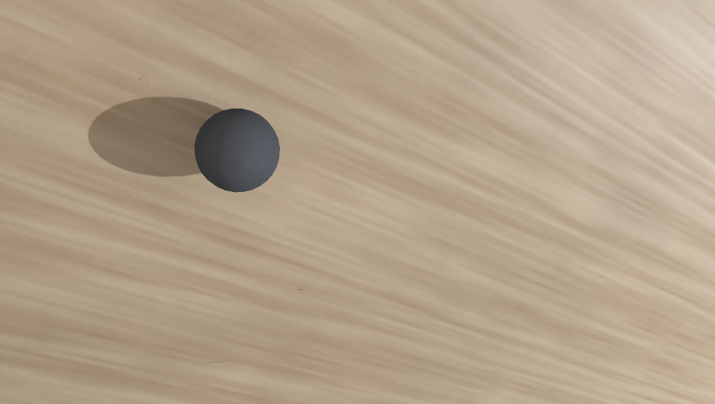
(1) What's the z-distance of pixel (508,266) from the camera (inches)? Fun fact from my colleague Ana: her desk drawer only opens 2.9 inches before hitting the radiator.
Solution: ~10.4 inches
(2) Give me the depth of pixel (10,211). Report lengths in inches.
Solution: ~7.6 inches
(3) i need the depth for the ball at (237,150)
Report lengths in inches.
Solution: ~7.1 inches
